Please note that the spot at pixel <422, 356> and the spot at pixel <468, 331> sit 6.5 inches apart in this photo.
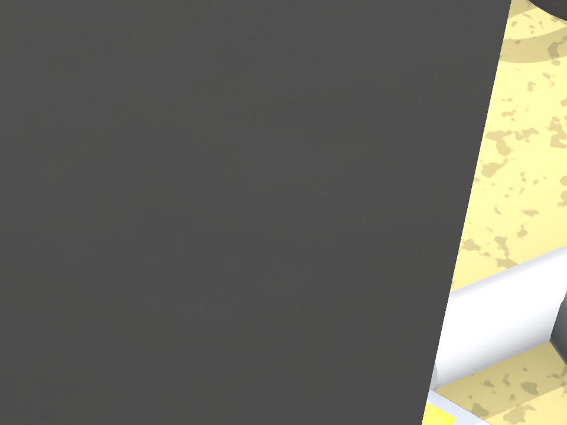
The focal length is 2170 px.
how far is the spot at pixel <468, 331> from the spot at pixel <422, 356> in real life 6.5 inches
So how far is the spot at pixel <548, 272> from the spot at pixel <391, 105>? 10.4 inches
